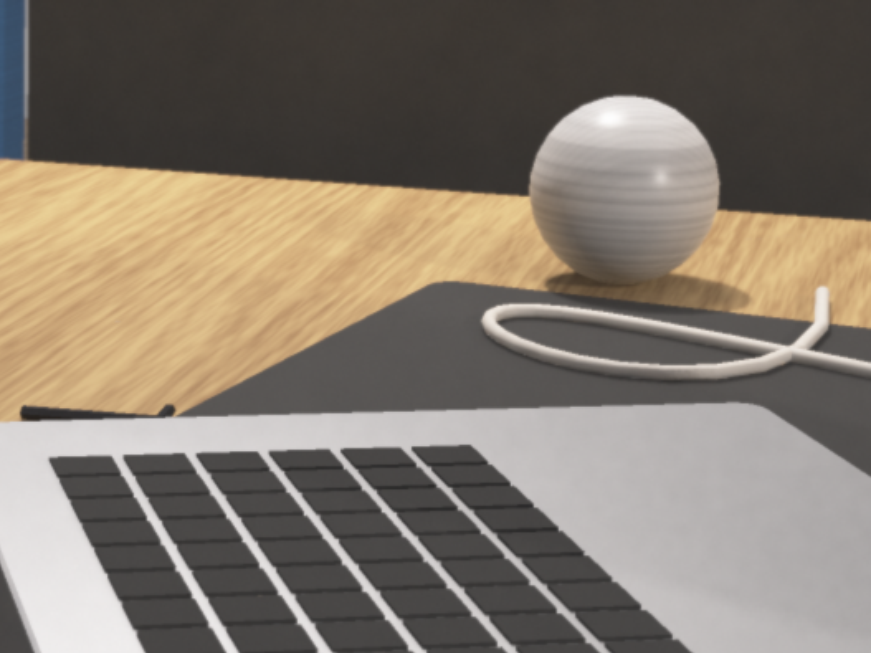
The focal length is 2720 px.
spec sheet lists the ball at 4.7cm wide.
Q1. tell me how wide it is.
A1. 4.7cm

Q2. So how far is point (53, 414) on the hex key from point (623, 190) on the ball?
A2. 19cm

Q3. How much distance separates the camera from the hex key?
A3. 56.2cm

